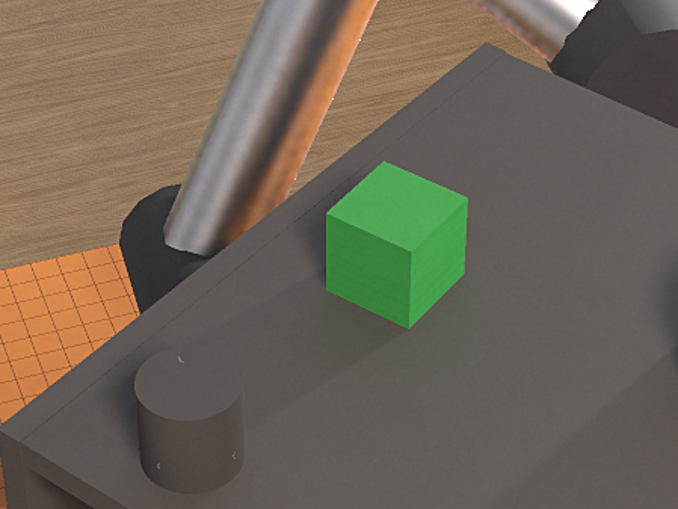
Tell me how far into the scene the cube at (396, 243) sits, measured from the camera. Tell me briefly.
About 70.5 centimetres.
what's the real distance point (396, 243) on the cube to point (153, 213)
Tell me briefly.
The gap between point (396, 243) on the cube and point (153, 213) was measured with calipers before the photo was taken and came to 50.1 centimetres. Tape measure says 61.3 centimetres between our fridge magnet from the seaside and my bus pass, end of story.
Straight line: 50.1 centimetres.
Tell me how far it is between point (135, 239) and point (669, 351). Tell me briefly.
52.7 centimetres
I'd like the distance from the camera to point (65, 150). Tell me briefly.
That's 298.5 centimetres.
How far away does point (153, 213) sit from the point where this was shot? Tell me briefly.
Depth: 122.8 centimetres.
